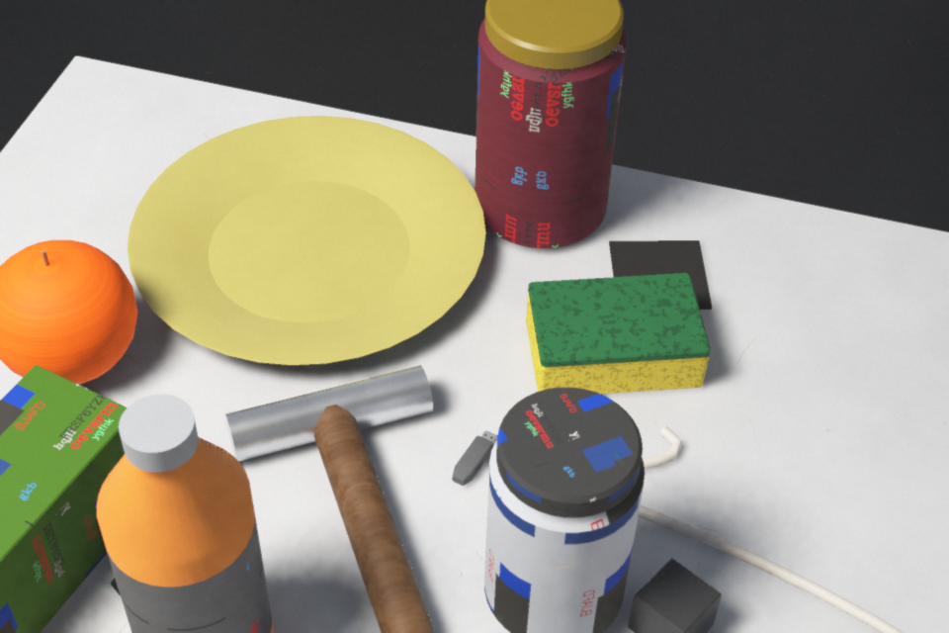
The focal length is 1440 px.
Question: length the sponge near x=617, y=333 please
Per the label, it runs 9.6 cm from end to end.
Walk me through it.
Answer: Actual size ≈ 9.6 cm (your figure)
Answer: 9.6 cm
